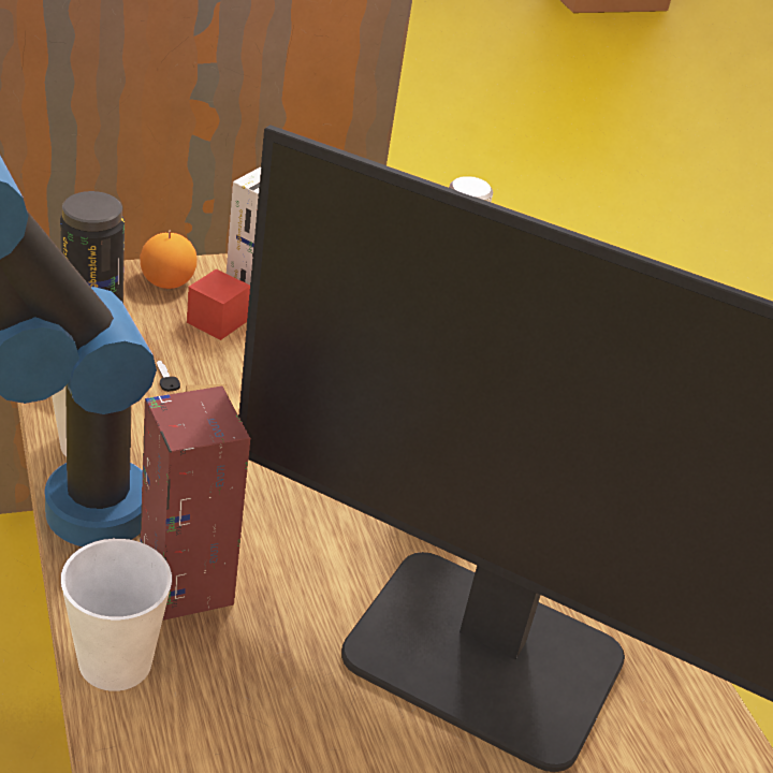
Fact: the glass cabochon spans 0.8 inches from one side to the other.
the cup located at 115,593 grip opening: 3.2 inches
